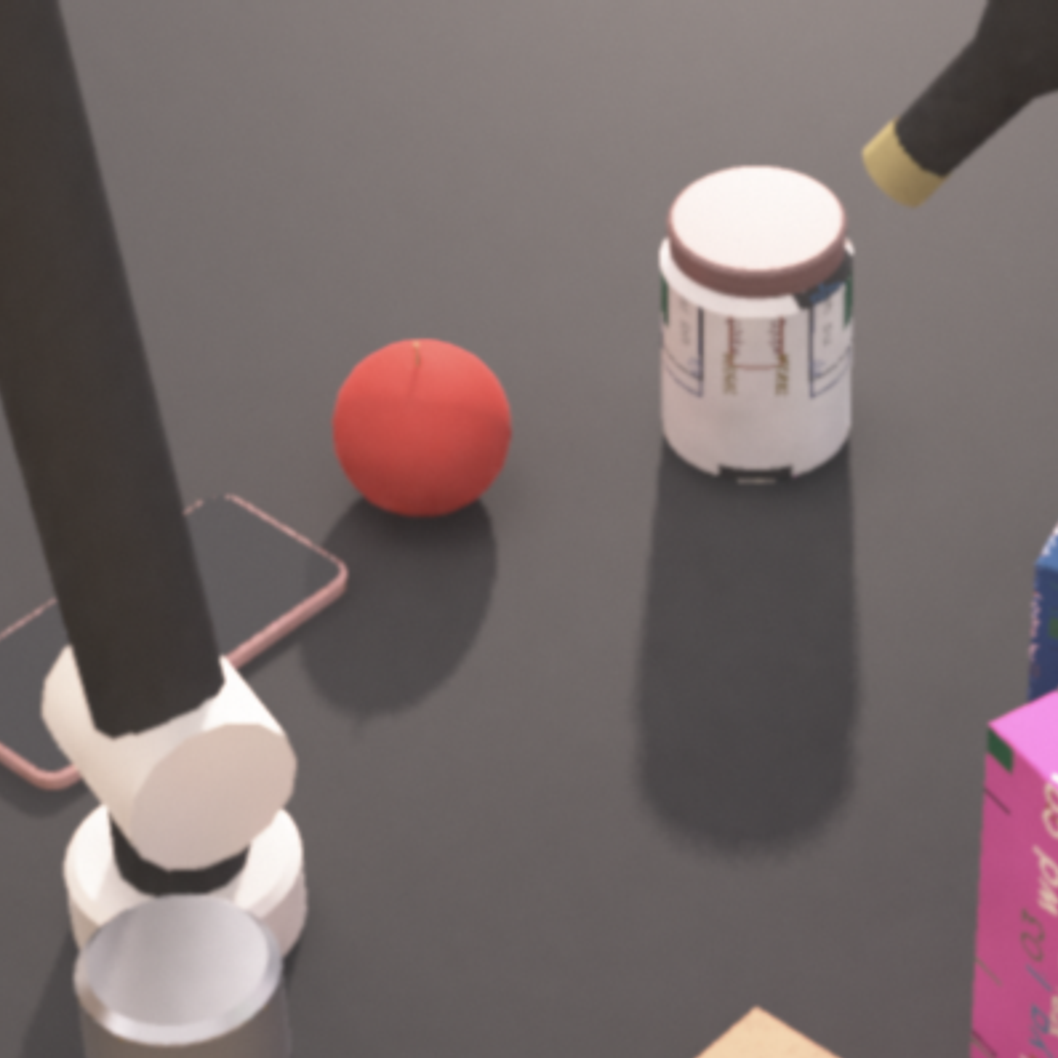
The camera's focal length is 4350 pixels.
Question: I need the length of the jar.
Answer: 0.4 feet

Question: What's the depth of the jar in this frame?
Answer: 5.6 feet

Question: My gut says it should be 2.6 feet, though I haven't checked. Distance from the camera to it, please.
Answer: 5.6 feet

